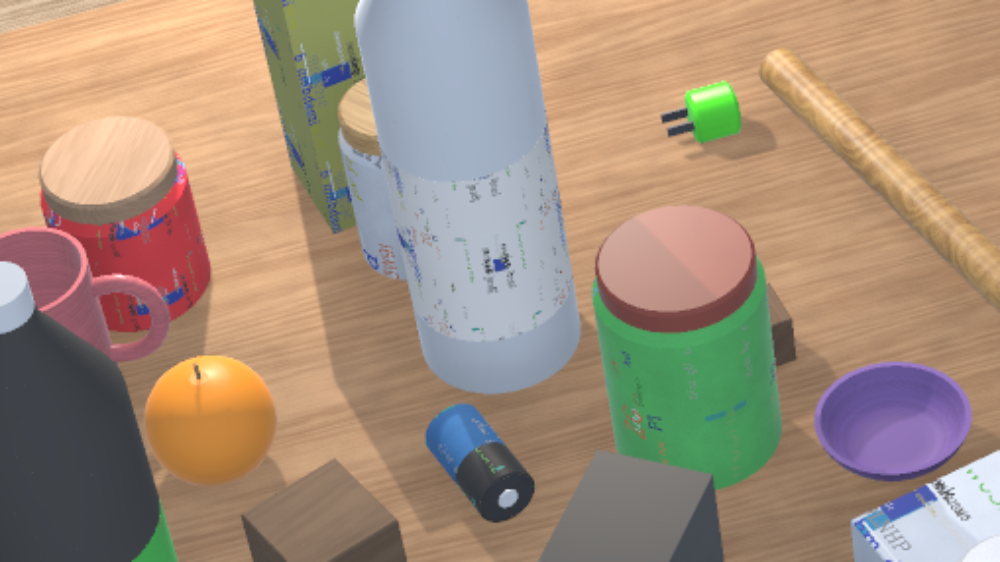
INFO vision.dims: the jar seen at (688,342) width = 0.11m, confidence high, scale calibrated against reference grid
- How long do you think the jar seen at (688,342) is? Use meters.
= 0.17
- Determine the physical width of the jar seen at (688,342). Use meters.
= 0.11
